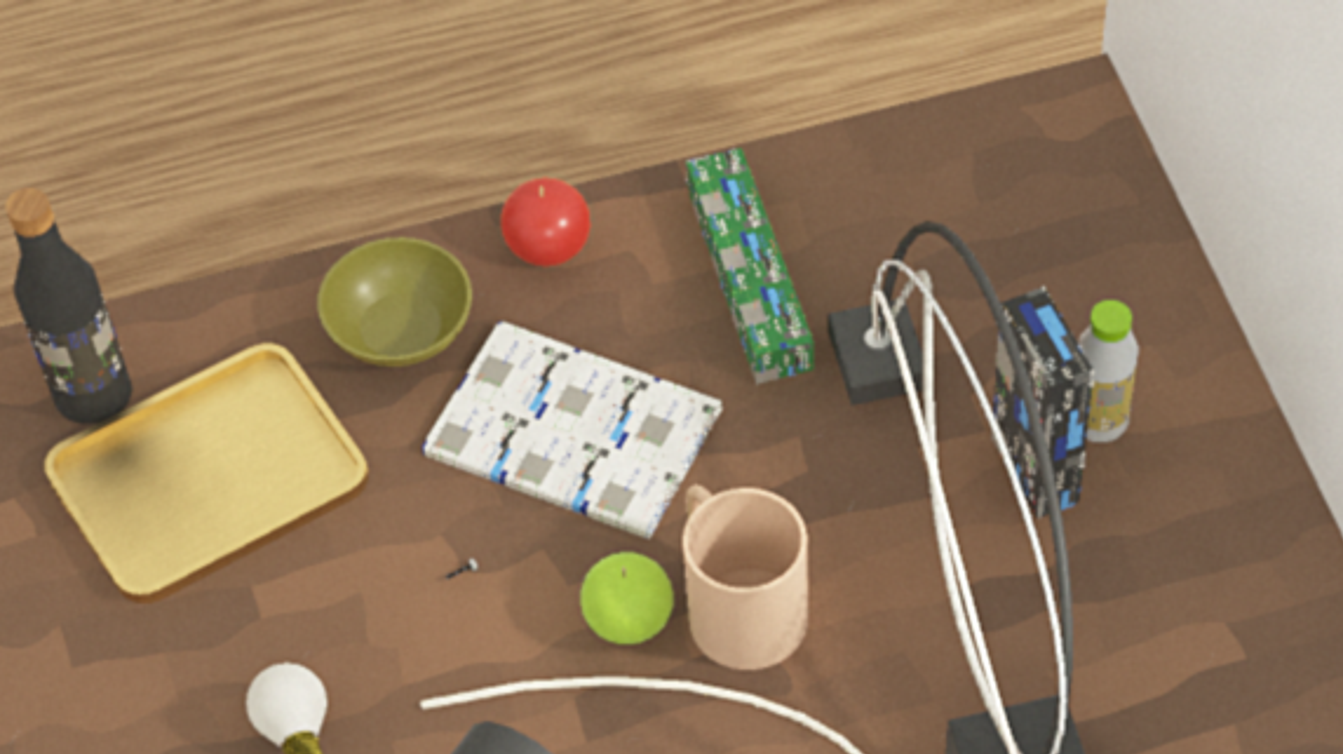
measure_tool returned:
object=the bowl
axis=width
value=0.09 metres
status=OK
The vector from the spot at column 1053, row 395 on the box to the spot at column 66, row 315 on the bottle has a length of 0.55 metres.
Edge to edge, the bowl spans 0.09 metres.
